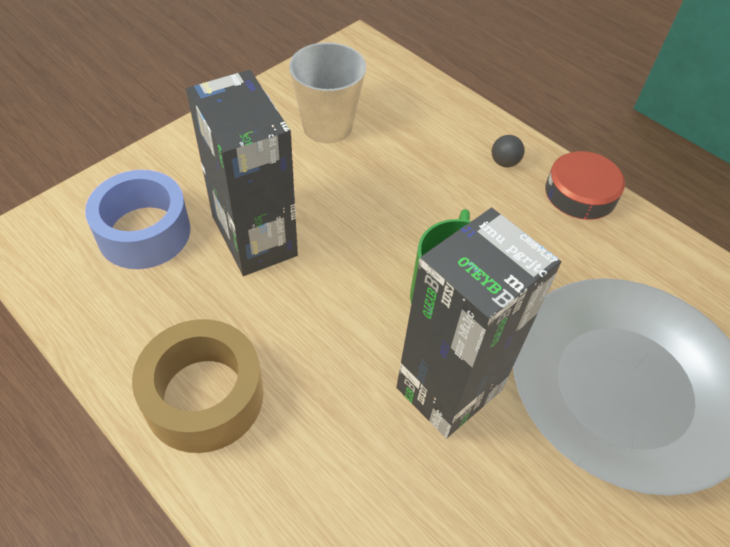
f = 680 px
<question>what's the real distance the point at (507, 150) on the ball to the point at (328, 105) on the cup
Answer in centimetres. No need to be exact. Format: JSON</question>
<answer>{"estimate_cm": 22}</answer>
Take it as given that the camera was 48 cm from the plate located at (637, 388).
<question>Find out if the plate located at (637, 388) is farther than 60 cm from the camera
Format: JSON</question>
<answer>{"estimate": false}</answer>
